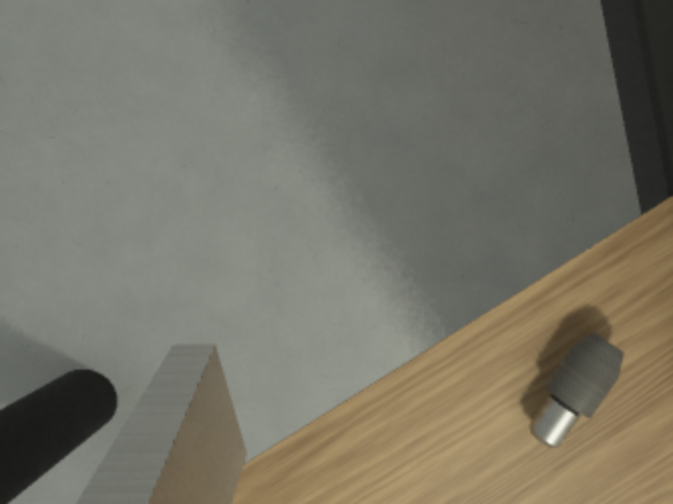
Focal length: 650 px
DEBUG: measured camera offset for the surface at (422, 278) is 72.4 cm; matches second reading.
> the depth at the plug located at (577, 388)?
Around 13.5 cm
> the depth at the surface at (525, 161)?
Around 70.3 cm
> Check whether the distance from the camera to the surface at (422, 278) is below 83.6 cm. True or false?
True
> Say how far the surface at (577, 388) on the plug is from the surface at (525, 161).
Around 60.5 cm
